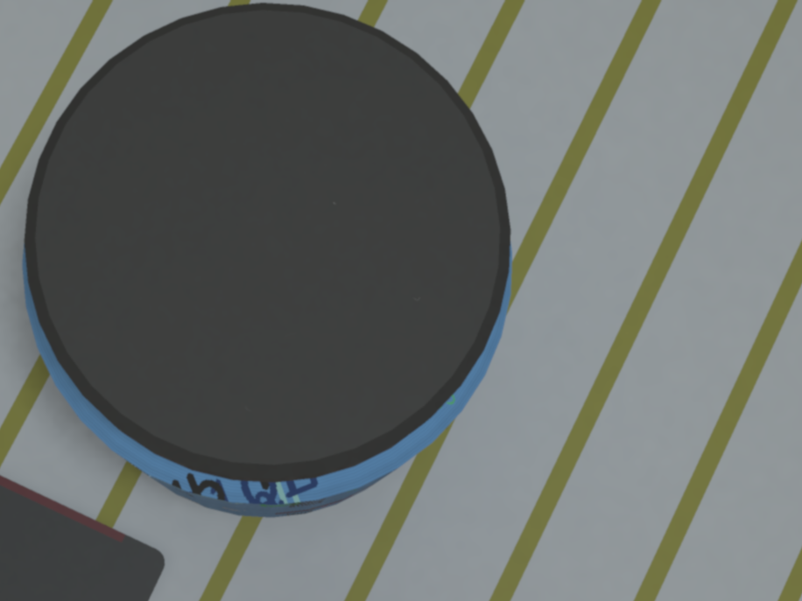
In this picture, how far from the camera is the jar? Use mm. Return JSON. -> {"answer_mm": 223}
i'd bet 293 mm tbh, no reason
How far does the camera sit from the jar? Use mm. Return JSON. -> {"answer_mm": 223}
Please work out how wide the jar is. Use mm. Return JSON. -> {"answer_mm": 80}
